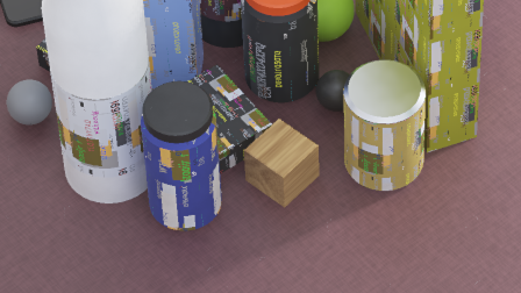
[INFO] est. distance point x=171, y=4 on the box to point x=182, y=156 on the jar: 17cm.
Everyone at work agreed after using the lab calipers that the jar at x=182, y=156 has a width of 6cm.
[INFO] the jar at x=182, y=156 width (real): 6cm.
